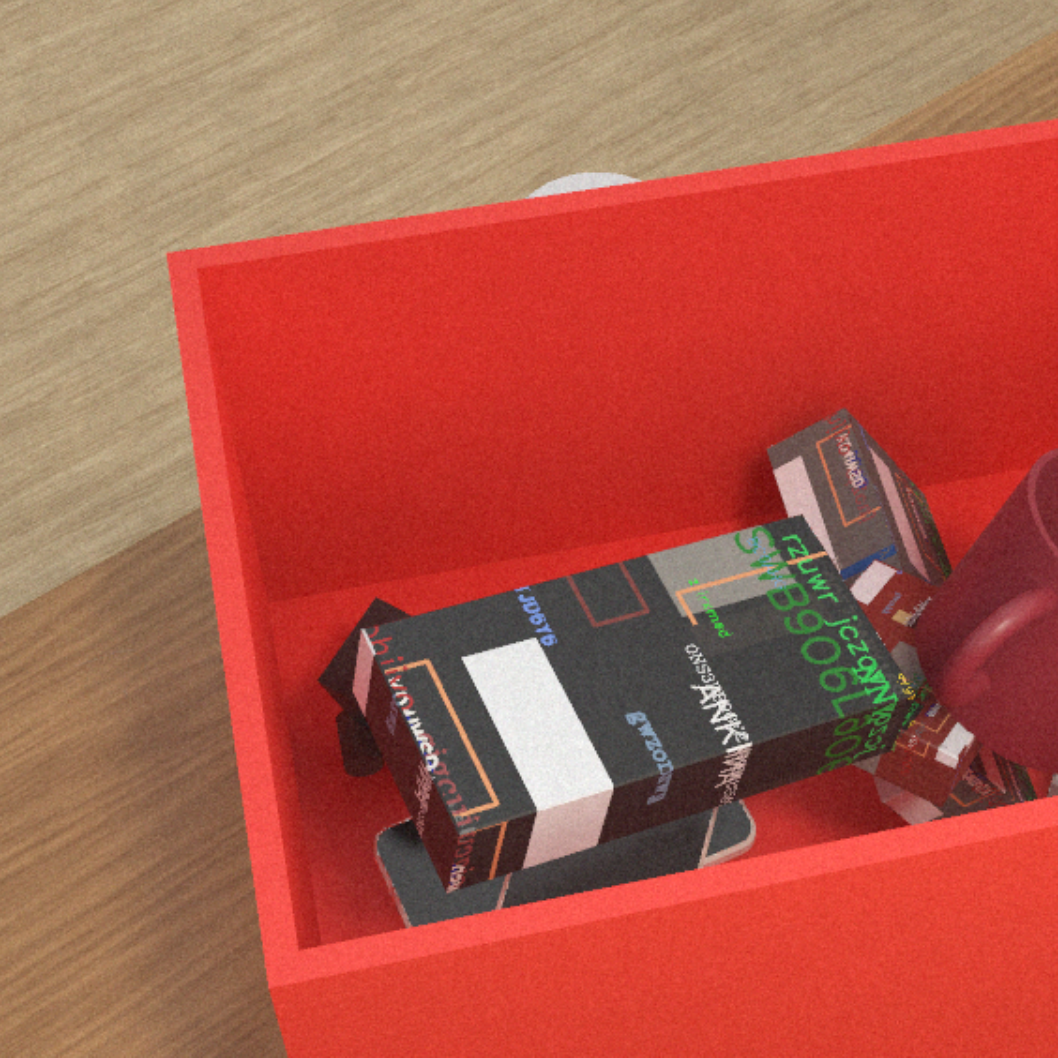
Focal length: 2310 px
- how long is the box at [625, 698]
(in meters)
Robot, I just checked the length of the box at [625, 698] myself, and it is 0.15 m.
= 0.15
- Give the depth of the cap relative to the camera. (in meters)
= 0.822
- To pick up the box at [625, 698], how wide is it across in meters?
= 0.079
